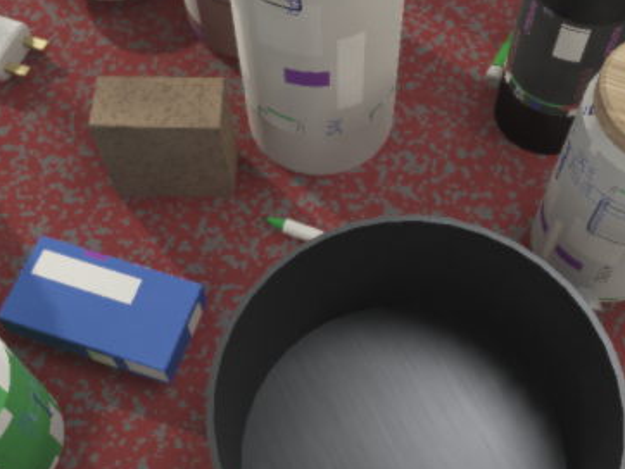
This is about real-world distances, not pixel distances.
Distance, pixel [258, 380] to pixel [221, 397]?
Around 6.8 centimeters.

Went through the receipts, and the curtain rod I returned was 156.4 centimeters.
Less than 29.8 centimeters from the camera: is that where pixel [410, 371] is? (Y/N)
N.

